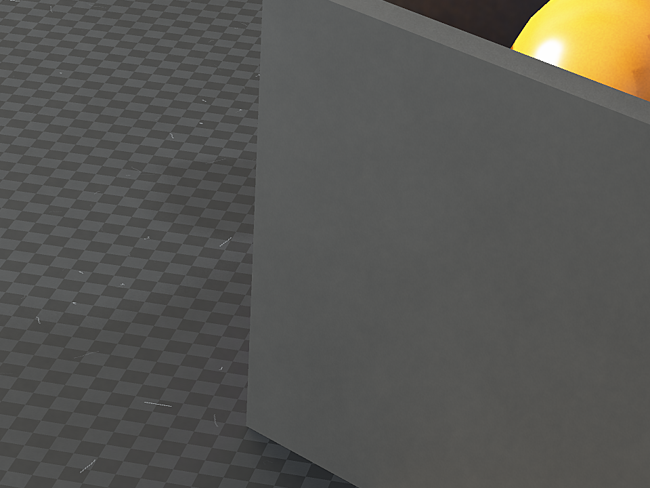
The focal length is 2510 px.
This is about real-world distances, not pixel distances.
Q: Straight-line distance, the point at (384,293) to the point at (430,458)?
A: about 5.7 cm
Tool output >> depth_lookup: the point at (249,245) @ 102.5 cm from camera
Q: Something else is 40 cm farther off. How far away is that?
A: 142.5 cm
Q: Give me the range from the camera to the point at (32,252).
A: about 101 cm
